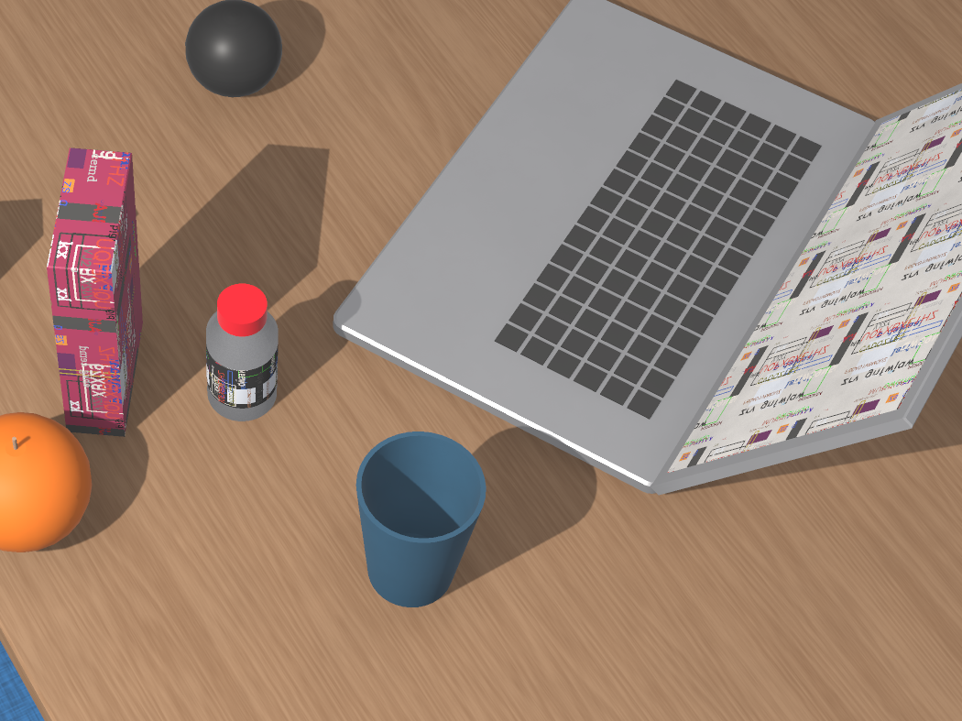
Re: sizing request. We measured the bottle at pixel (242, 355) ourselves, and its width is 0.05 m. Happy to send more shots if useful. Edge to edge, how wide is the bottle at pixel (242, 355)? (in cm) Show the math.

Actual size: about 5.0 cm (as stated)
No estimate is needed, so the answer is 5.0 cm.
